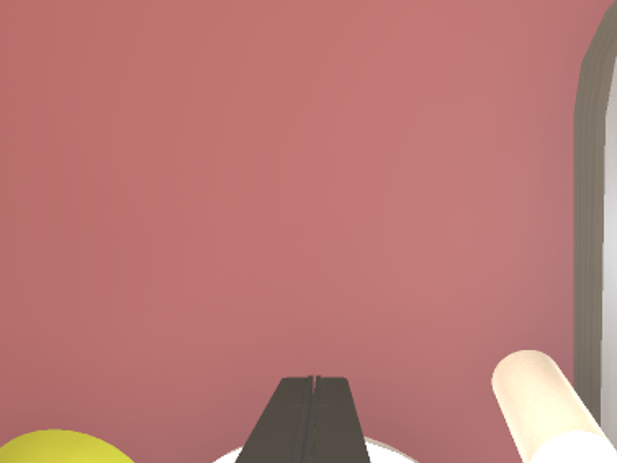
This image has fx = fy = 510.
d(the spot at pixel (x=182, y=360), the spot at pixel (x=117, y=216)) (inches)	1.8
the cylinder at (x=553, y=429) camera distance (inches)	4.2
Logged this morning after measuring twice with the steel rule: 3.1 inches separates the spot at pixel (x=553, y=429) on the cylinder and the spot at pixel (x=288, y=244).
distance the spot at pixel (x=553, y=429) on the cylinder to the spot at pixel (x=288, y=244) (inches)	3.1
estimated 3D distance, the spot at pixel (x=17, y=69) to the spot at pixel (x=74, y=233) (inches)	1.7
